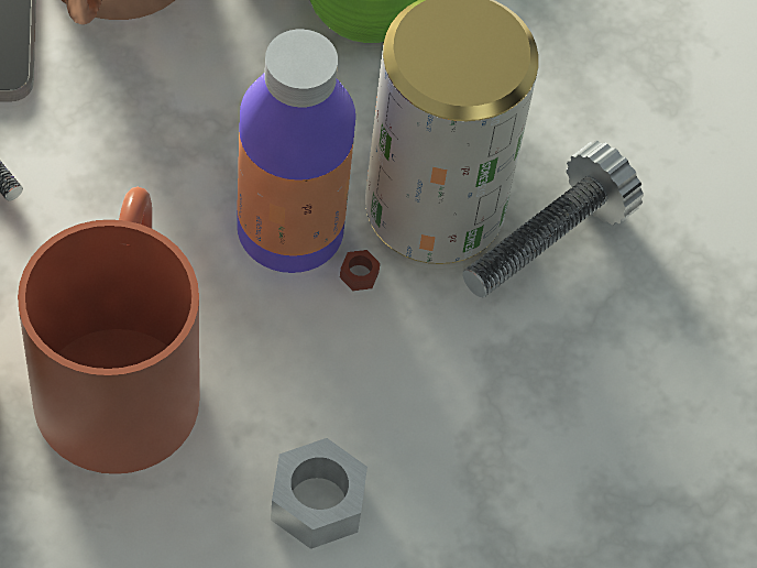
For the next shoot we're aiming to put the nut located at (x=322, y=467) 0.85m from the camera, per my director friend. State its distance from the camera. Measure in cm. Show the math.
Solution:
Physical span ≈ 3.8 cm
Edges: (274, 487), (363, 499)
Apparent span = sqrt((363 - 274)^2 + (499 - 487)^2) = 90 px
Focal length ≈ 2210 px
Depth = focal length * physical span / apparent span = 2210 * 3.8 / 90 = 93.3 cm
